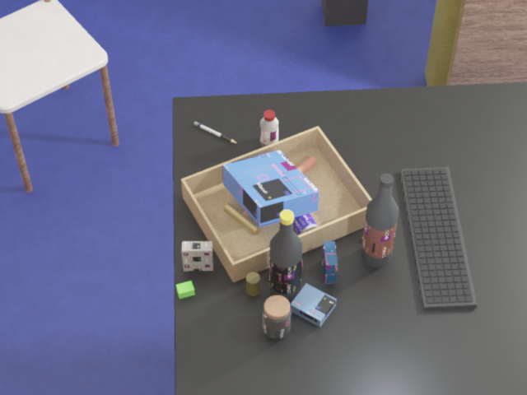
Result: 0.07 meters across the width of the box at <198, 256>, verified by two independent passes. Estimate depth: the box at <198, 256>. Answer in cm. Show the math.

Physical span ≈ 7.0 cm (as stated)
Edge pixels: (182, 255), (212, 255)
Span in the image = 212 − 182 = 30 px
Focal length ≈ 1080 px
Depth = focal length × physical span / span in the image = 1080 × 7.0 / 30 = 252.0 cm
